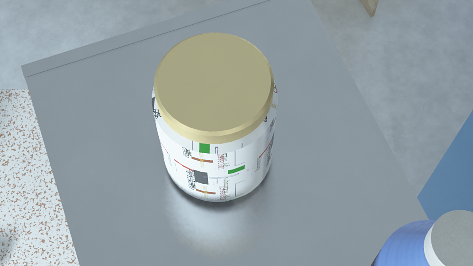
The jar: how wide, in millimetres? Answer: Approximately 77 millimeters.
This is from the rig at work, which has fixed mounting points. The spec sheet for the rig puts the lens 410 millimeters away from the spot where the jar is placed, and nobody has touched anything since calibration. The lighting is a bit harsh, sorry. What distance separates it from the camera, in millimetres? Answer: 410 millimeters.
